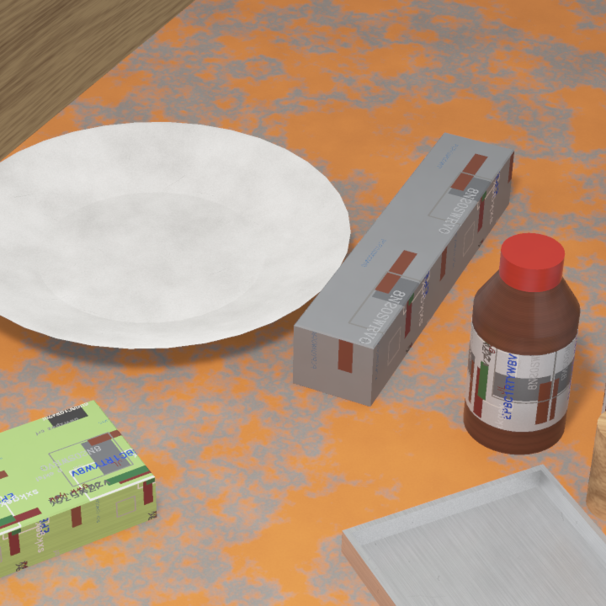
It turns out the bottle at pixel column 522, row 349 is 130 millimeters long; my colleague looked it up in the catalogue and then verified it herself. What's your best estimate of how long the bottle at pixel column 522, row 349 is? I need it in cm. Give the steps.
Physical size = 13.0 cm (from the question)
So the length is 13.0 cm.
